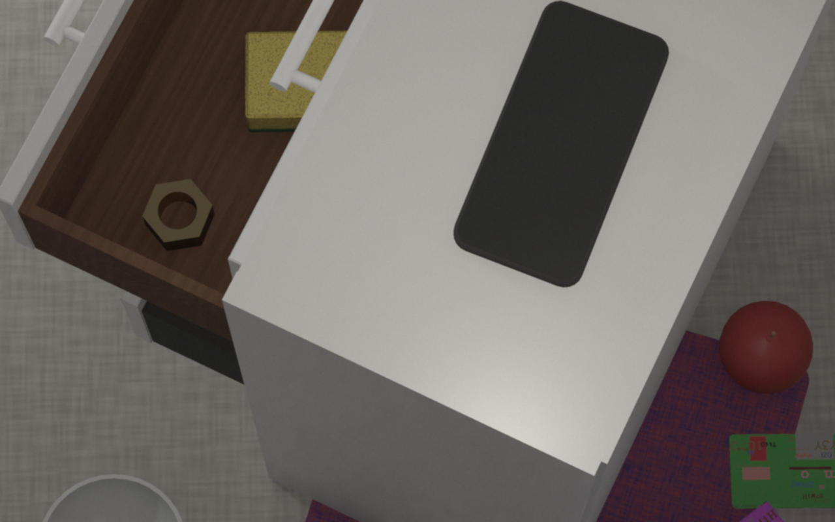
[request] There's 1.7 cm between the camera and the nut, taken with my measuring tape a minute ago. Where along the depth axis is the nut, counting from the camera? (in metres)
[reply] It looks closer to 1.66 m, so I'd double-check that 1.7 cm.
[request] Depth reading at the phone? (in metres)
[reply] Approx. 1.43 m
